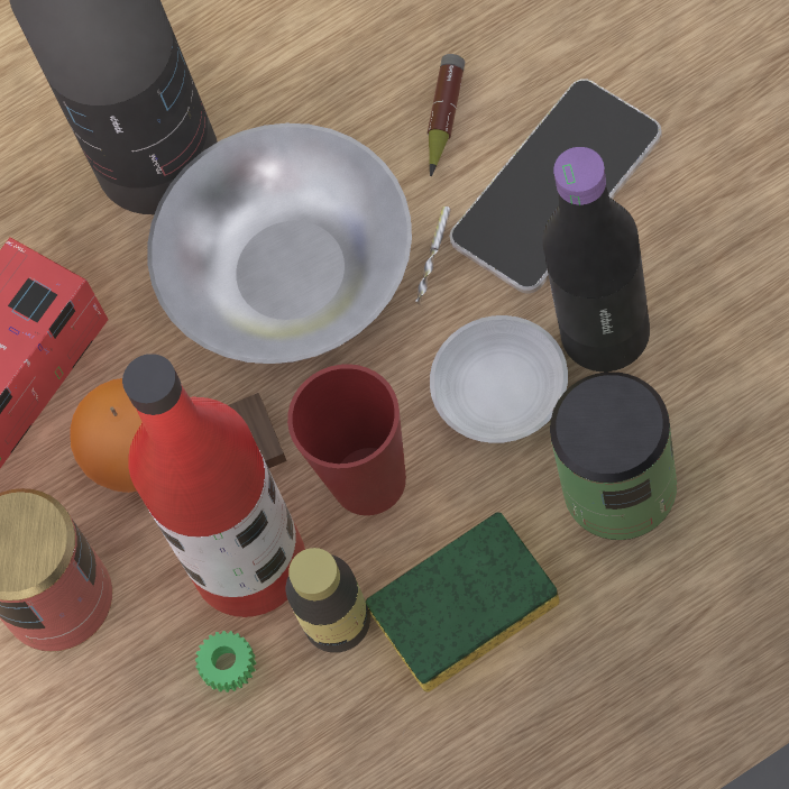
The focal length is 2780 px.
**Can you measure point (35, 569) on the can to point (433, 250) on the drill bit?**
0.36 meters

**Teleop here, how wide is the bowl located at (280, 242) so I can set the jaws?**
0.18 meters

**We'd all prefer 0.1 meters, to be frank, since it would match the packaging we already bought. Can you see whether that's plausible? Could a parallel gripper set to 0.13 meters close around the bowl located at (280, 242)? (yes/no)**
no

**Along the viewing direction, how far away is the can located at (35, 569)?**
1.71 meters

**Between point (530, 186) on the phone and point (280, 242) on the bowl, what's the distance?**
0.18 meters

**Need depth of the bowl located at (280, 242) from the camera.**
1.9 meters

